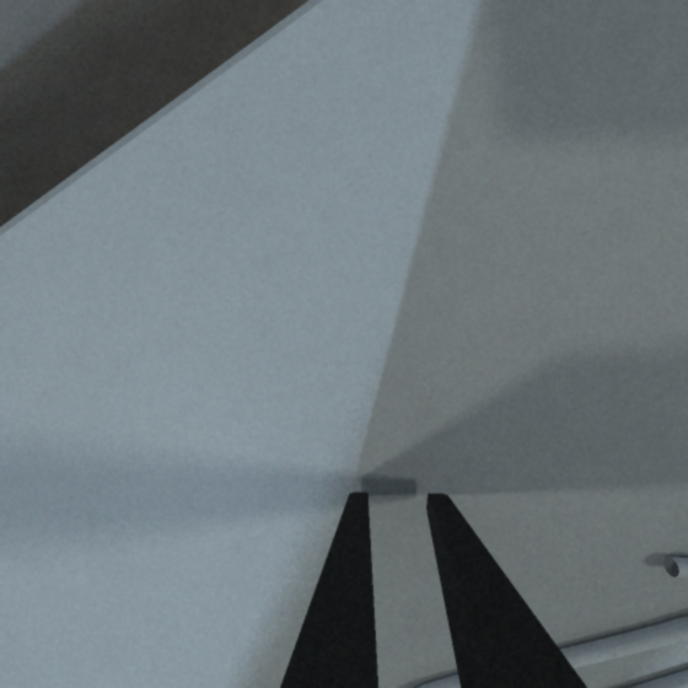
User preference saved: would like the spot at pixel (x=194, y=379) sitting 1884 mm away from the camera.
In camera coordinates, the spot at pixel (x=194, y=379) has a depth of 85 mm.
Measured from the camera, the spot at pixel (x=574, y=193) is 73 mm away.
